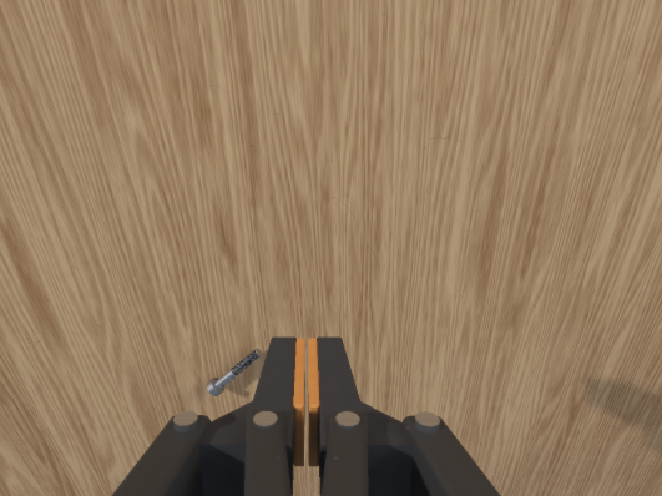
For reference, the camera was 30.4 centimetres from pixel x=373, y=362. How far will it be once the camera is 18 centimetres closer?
12.4 centimetres
